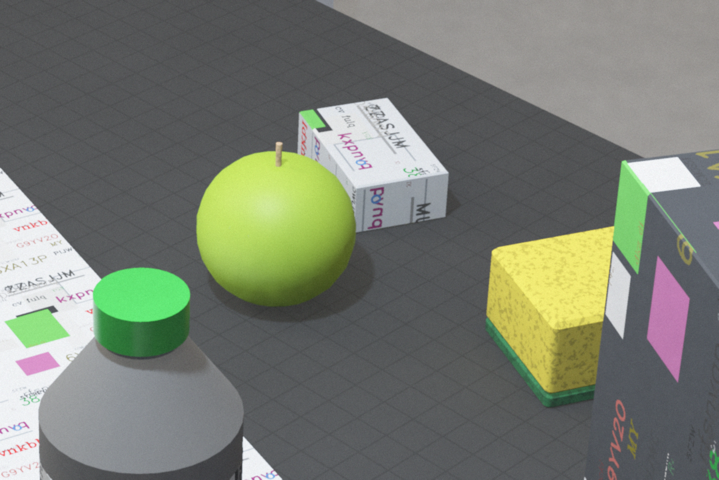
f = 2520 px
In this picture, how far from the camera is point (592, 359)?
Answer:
0.982 m
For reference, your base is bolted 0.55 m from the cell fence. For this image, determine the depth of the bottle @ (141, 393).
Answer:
0.776 m
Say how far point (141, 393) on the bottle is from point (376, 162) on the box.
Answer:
0.336 m
